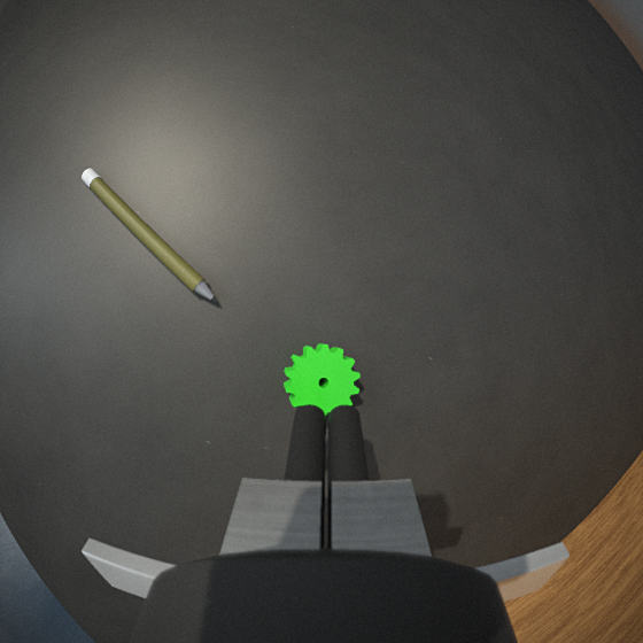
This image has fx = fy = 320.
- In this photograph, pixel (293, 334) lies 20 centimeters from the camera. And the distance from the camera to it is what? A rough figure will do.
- 20 centimeters
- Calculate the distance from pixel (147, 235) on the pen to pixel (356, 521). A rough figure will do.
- 19 centimeters
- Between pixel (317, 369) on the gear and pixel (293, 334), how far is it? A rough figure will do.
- 3 centimeters
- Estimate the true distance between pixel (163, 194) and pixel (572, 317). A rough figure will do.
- 37 centimeters
